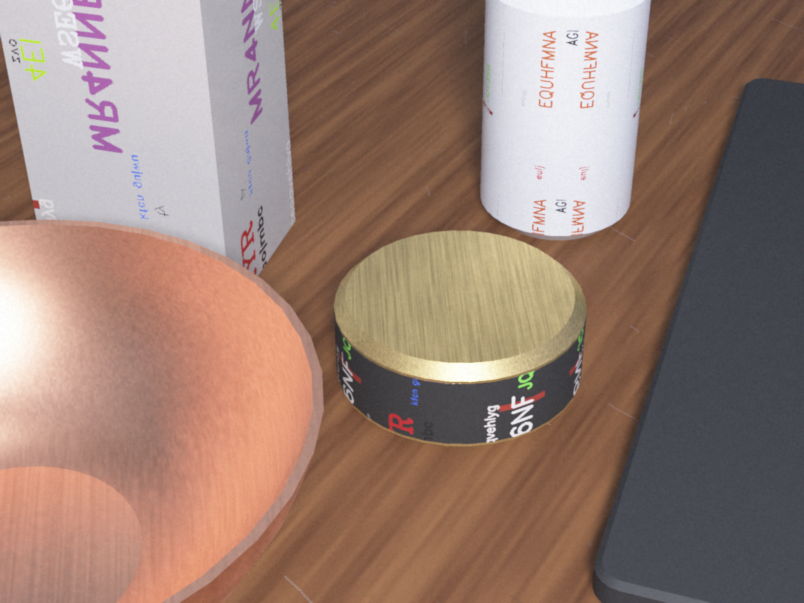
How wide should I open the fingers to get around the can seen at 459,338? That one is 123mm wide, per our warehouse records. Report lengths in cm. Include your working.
True size ≈ 12.3 cm (given)
So the width is 12.3 cm.
